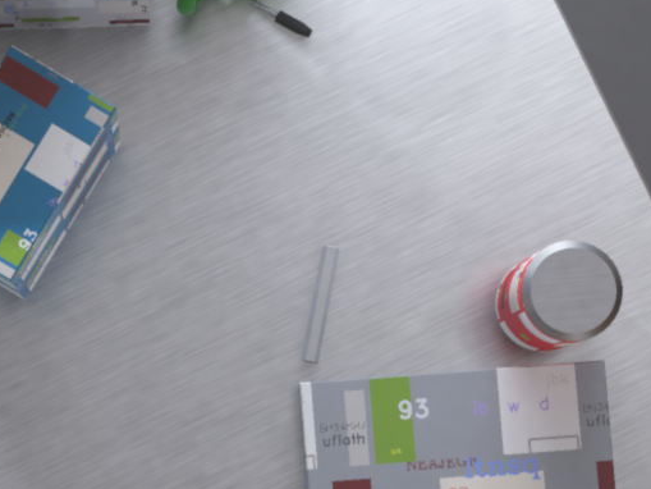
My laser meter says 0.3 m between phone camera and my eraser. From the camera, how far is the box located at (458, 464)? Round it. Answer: roughly 1.7 m
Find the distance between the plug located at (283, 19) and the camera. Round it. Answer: roughly 1.7 m
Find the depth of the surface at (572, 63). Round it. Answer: roughly 1.7 m
